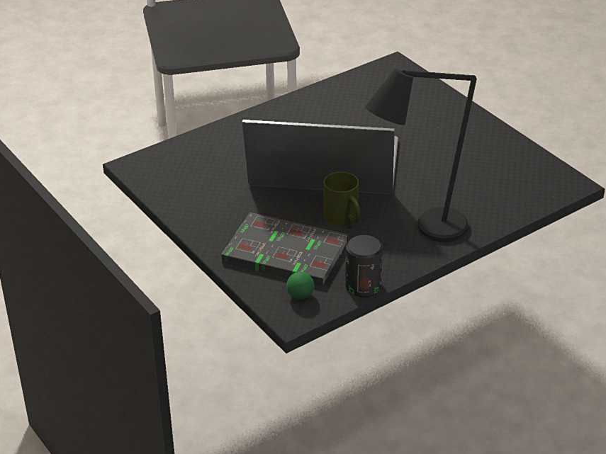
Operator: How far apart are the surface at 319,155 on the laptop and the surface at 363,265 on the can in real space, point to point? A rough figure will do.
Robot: Approx. 0.4 m.
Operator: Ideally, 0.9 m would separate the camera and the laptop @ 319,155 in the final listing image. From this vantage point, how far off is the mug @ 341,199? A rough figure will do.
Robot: Approx. 2.8 m.
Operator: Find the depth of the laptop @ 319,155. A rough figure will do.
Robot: Approx. 2.9 m.
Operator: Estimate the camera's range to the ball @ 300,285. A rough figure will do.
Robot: Approx. 2.6 m.
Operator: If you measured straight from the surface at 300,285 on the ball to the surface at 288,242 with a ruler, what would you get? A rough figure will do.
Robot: Approx. 0.2 m.
